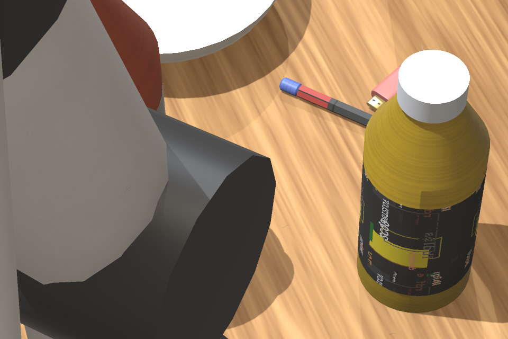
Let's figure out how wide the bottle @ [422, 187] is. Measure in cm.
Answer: It's about 5.4 centimetres across.
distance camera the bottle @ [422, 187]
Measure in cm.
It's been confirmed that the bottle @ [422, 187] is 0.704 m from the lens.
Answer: Using the given value, 70.4 centimetres.
